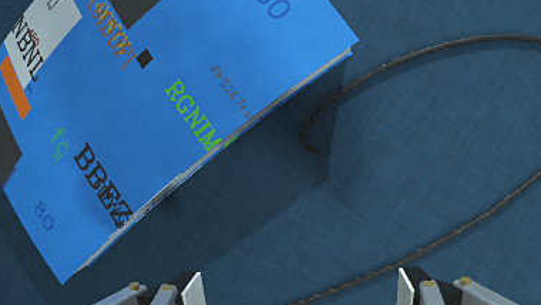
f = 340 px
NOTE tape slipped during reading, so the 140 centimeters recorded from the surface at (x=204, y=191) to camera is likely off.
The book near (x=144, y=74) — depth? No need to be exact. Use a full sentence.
The book near (x=144, y=74) sits 16 centimeters from the camera.
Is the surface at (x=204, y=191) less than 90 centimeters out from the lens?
yes
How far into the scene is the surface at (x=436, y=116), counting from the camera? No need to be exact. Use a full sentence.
Seen from the camera, the surface at (x=436, y=116) lies at a depth of 17 centimeters.
